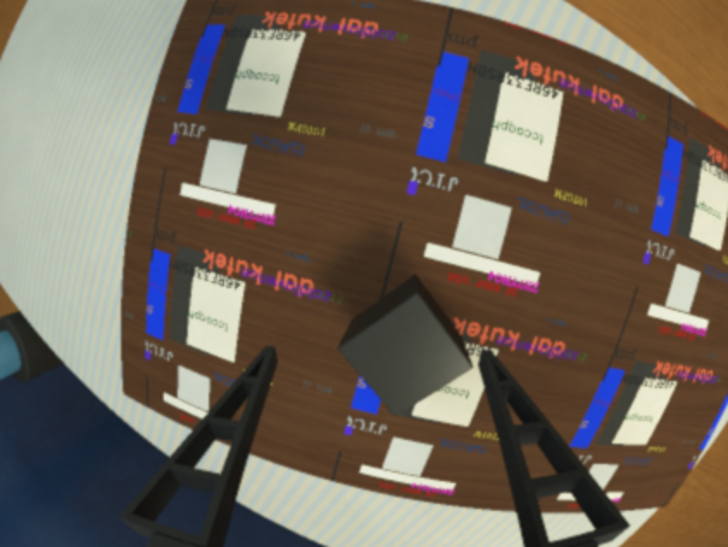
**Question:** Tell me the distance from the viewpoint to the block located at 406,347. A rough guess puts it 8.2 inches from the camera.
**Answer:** 7.5 inches

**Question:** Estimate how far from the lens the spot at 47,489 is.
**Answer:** 12.7 inches

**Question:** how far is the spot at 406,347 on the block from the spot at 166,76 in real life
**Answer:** 10.8 inches

